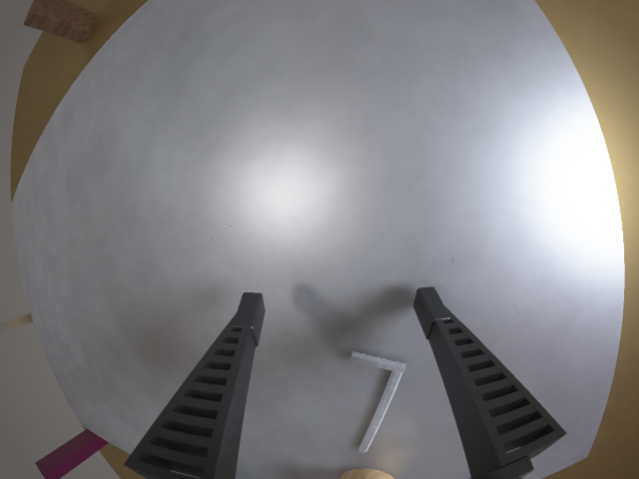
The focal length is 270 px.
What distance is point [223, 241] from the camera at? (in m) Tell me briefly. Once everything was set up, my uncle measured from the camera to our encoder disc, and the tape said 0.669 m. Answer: The range from the camera to point [223, 241] is 0.163 m.
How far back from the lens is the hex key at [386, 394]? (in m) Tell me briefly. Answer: The z-distance from the camera to the hex key at [386, 394] is 0.141 m.
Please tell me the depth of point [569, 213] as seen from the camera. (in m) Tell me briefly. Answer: Point [569, 213] has a depth from the camera of 0.106 m.
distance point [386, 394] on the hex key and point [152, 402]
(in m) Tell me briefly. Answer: Straight-line distance, point [386, 394] on the hex key to point [152, 402]: 0.251 m.
